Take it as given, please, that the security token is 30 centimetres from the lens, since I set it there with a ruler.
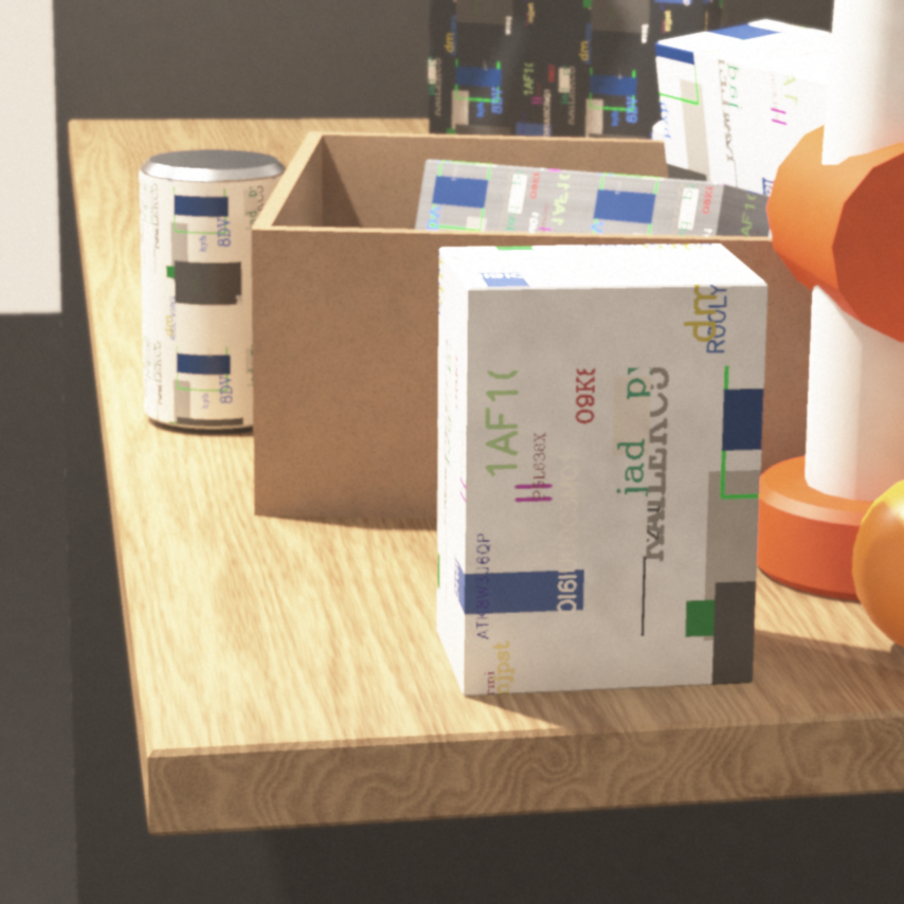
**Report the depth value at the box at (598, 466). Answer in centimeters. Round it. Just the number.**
95

